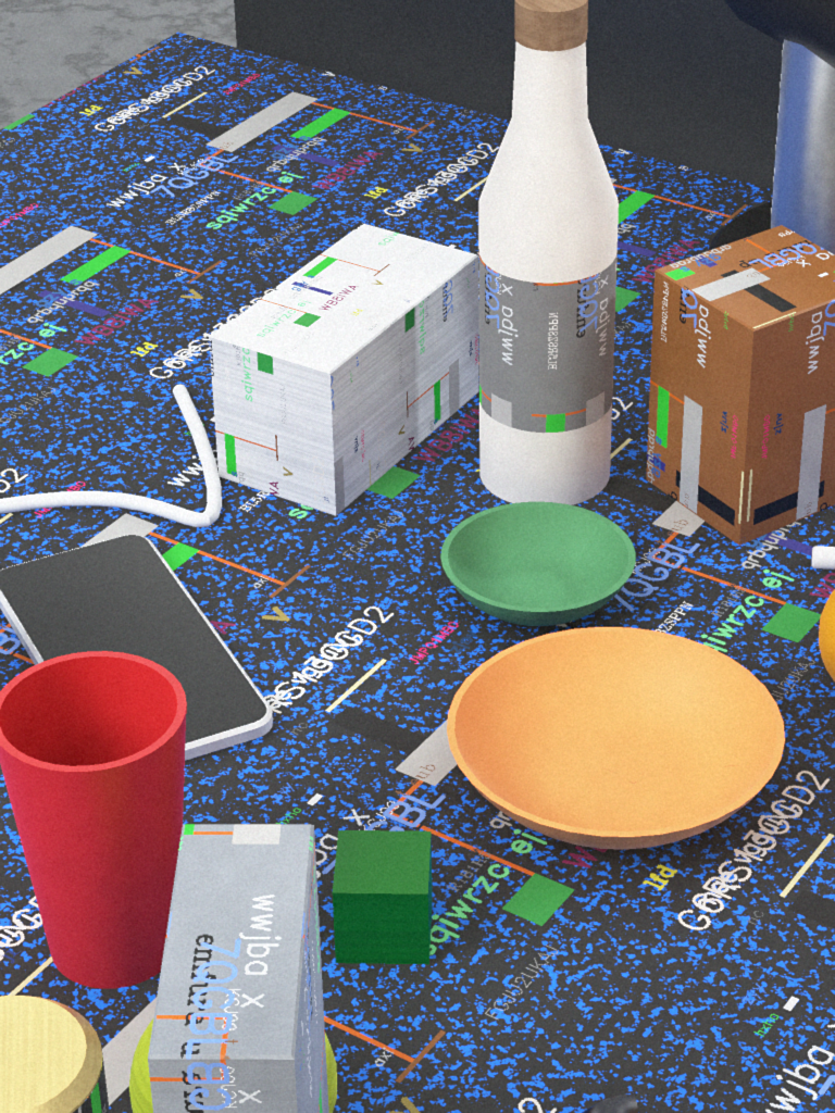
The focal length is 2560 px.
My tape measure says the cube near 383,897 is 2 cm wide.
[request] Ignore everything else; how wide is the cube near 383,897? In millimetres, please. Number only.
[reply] 20
